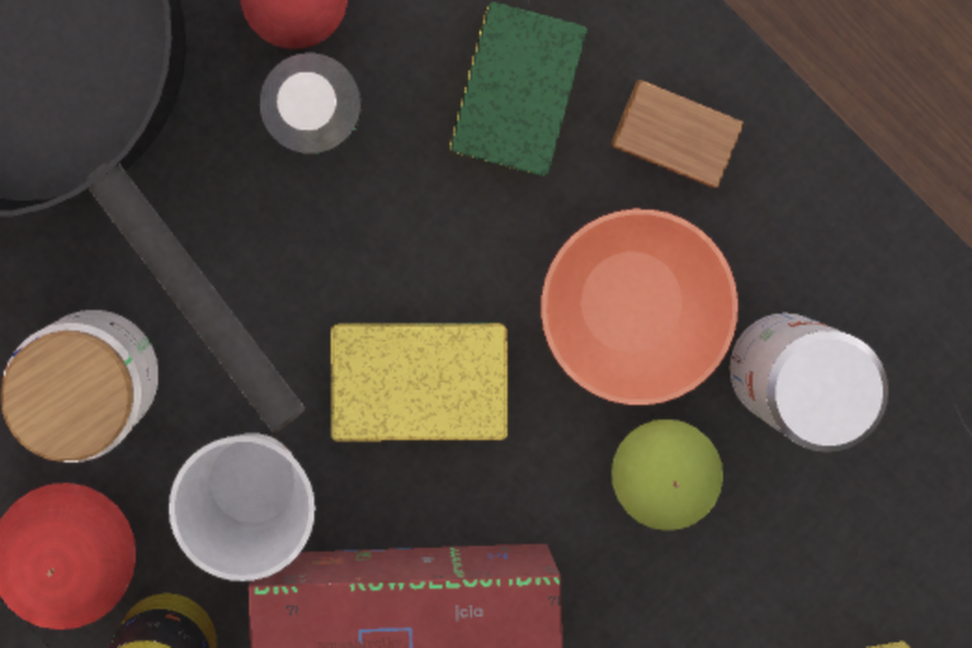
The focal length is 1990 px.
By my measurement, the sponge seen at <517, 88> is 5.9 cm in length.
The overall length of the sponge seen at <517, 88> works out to 5.9 cm.
